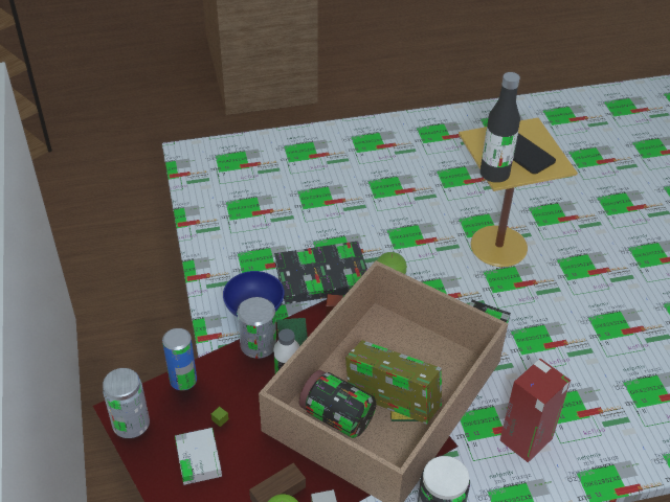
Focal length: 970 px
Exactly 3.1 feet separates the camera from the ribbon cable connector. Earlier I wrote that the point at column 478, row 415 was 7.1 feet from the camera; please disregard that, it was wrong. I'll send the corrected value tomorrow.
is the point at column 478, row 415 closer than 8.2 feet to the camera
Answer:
yes
